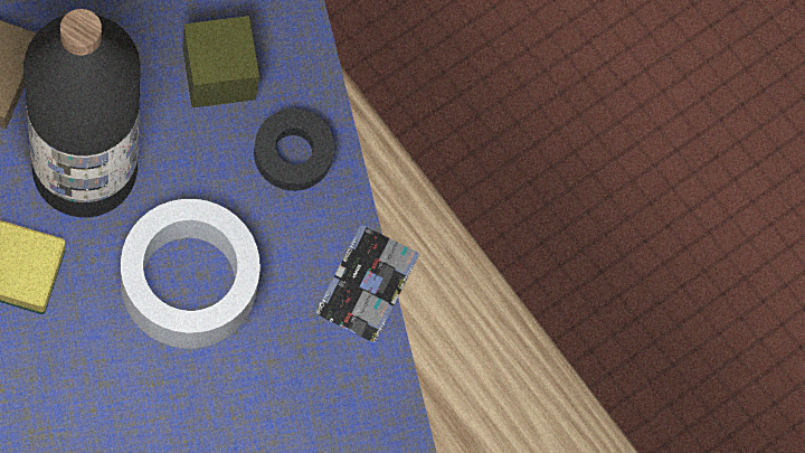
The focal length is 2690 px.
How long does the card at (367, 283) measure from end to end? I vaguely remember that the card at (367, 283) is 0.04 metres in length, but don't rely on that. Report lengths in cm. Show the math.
Distance from the camera ≈ 220.2 cm
Edge pixels: (345, 328), (390, 238)
Size in the image = √((390 − 345)² + (328 − 238)²) = 101 px
Physical size = distance from the camera × size in the image ÷ focal length = 220.2 × 101 ÷ 2690 = 8.3 cm
